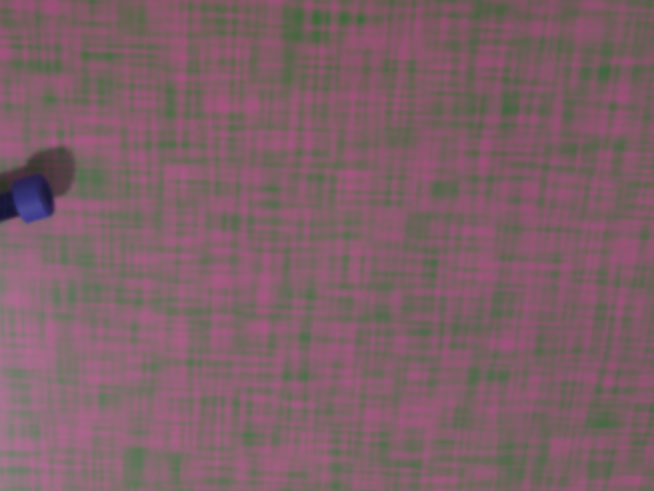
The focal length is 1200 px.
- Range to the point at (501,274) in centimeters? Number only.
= 22
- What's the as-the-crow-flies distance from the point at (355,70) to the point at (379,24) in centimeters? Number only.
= 0.9
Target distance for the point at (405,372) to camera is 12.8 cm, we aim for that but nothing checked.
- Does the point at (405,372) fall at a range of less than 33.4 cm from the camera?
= yes
